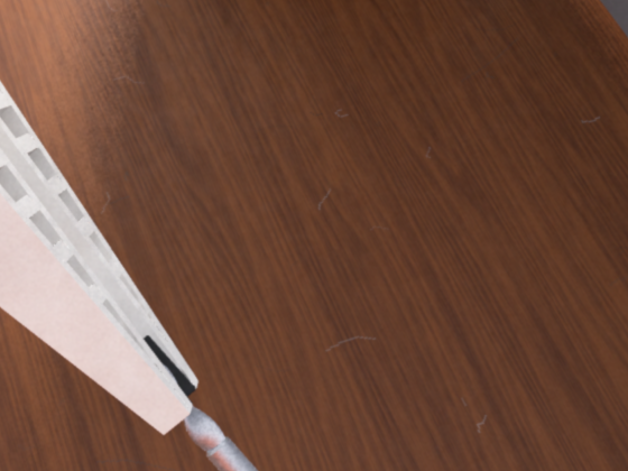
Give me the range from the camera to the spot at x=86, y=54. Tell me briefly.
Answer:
The spot at x=86, y=54 is at a depth of 51.6 centimeters.
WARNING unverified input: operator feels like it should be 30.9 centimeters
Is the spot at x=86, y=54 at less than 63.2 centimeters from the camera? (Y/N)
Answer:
Y
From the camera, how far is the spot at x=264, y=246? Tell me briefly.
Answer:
In camera coordinates, the spot at x=264, y=246 has a depth of 46 centimeters.
